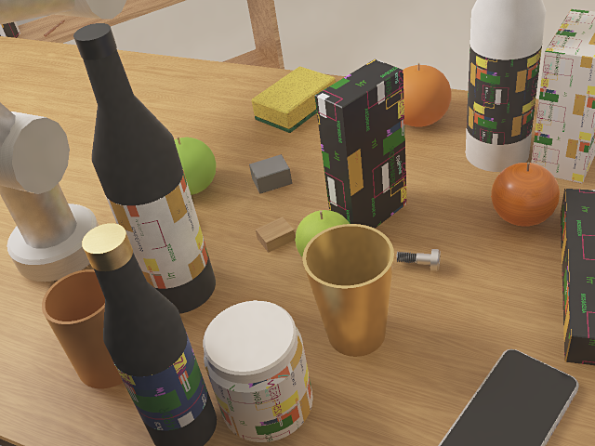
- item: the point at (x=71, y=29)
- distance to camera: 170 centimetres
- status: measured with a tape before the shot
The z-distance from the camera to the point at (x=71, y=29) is 170 centimetres.
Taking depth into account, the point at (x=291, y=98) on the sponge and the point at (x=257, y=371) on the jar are 50 centimetres apart.
